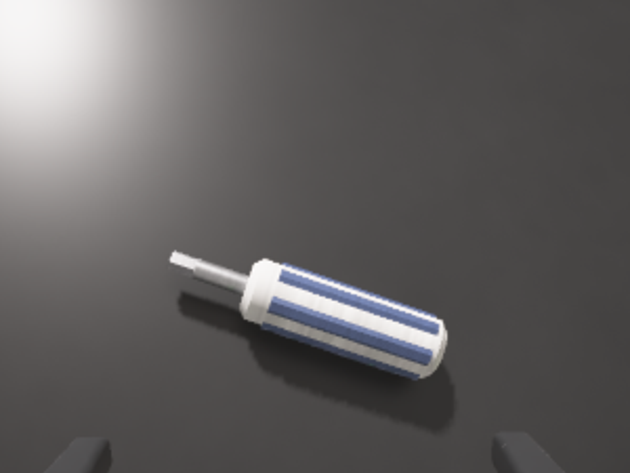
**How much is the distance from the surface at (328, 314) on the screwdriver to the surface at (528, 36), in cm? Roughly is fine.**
Approx. 21 cm.

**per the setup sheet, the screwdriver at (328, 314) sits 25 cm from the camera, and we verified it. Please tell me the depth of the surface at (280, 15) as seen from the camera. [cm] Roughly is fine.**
Approx. 33 cm.

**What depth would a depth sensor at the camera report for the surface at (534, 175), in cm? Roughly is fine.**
Approx. 32 cm.

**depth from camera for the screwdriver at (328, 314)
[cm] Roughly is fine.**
25 cm.

